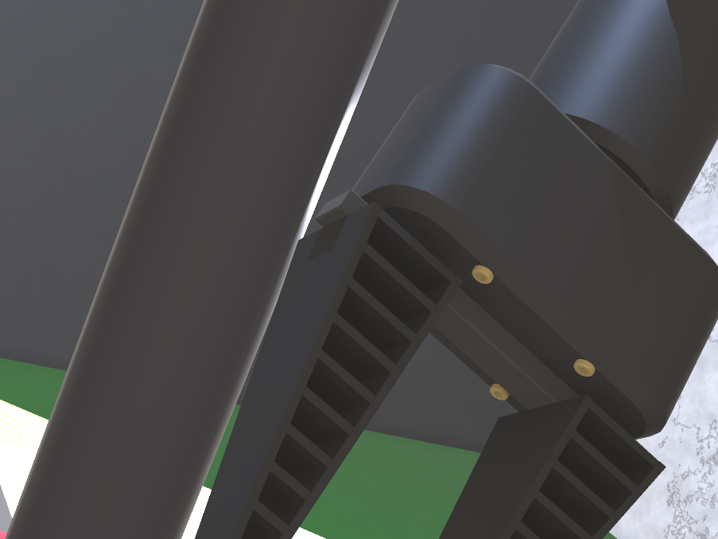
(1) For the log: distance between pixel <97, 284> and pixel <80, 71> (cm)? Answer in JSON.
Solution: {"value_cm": 50}
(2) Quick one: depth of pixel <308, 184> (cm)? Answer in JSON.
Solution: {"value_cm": 65.2}
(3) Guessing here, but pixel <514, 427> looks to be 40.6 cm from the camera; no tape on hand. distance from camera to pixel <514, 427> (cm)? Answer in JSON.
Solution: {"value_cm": 39.6}
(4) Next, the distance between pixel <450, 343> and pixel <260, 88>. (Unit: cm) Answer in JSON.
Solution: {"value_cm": 24.7}
